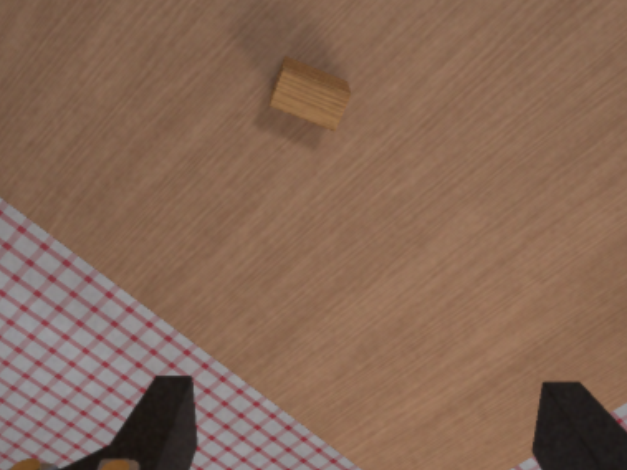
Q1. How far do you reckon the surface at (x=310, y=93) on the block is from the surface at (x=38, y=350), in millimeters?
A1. ~1183 mm

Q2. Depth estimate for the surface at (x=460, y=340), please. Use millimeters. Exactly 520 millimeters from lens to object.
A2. 520 mm

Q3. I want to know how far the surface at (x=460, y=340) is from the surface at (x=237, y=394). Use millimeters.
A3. ~917 mm

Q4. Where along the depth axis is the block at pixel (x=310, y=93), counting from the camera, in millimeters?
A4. ~377 mm

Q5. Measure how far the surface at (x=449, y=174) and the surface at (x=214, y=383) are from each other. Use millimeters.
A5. ~1013 mm

